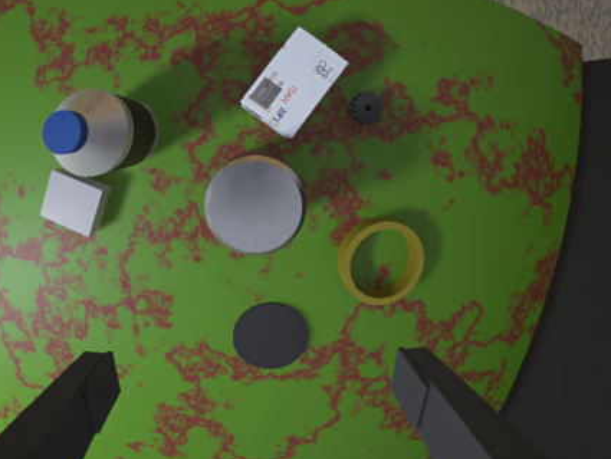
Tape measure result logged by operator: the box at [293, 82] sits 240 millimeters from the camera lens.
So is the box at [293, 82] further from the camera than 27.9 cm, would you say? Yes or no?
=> no
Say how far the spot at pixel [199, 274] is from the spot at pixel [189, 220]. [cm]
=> 4.7 cm
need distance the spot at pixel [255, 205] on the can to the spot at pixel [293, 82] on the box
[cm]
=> 9.4 cm
